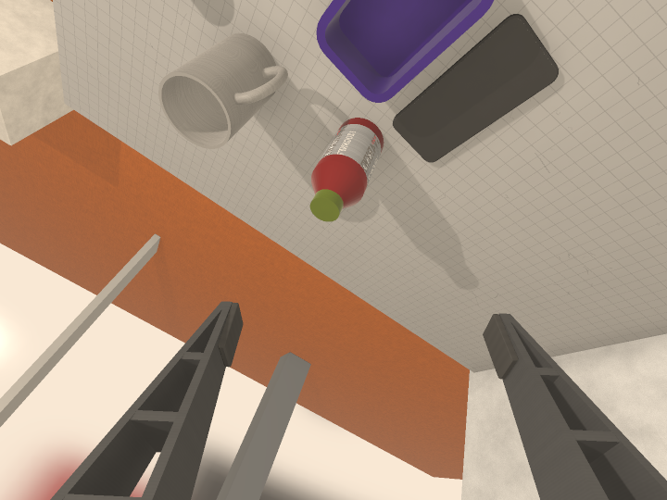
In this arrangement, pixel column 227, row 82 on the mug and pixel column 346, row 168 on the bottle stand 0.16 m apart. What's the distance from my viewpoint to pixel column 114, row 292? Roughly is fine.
2.84 m
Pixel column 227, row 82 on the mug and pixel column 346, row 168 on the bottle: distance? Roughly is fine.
0.16 m
